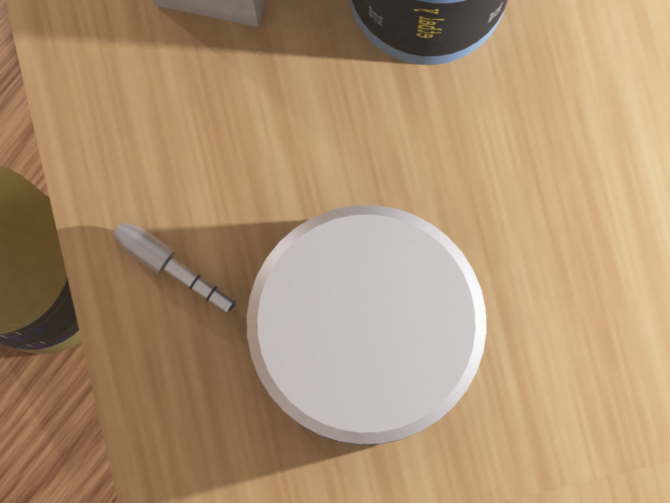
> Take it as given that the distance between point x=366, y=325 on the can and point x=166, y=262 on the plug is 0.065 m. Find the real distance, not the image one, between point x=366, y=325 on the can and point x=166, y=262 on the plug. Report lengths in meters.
0.065
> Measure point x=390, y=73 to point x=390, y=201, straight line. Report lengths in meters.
0.039
